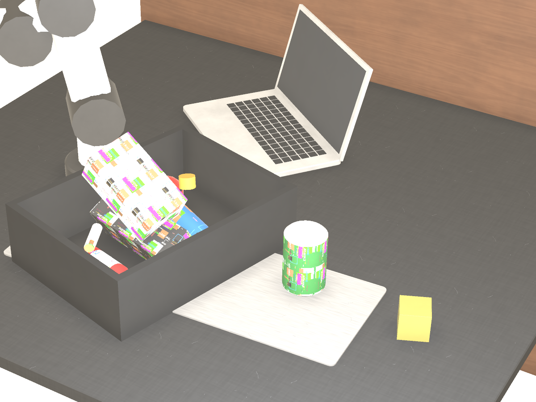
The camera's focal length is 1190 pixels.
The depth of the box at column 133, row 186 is 1.98 metres.
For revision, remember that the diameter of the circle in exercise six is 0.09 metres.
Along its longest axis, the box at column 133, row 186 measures 0.16 metres.
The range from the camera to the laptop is 2.52 metres.
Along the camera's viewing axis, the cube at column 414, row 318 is 1.89 metres out.
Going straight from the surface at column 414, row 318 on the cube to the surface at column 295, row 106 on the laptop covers 0.76 metres.
